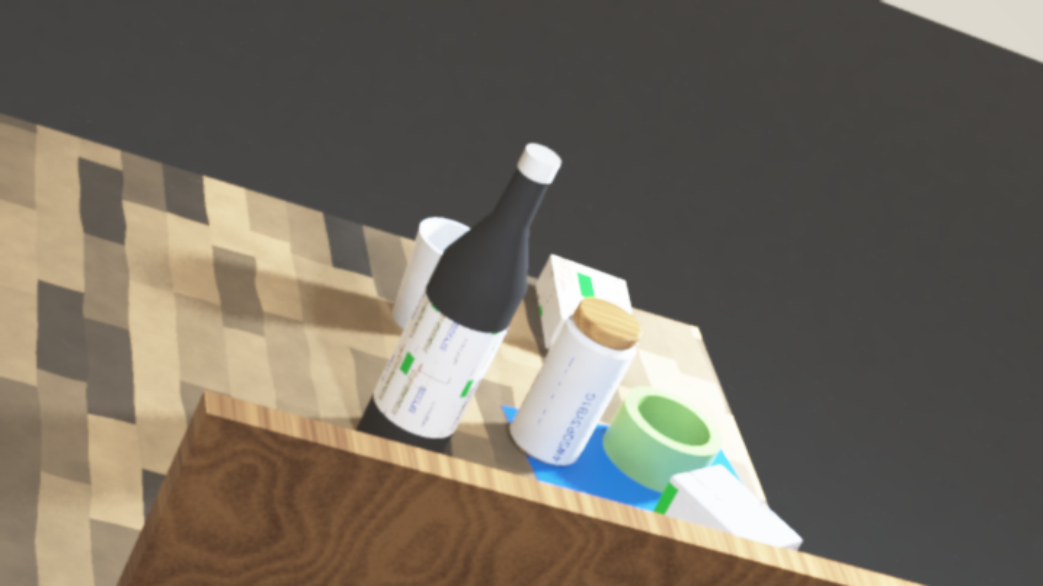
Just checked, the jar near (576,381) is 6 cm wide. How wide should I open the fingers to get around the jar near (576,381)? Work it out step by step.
Actual span = 6.0 cm (as stated)
No estimate is needed, so the answer is 6.0 cm.
